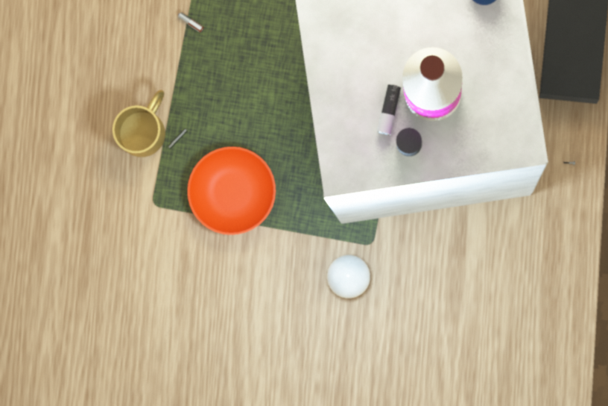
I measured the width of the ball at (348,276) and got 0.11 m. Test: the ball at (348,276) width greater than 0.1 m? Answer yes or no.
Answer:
Yes.
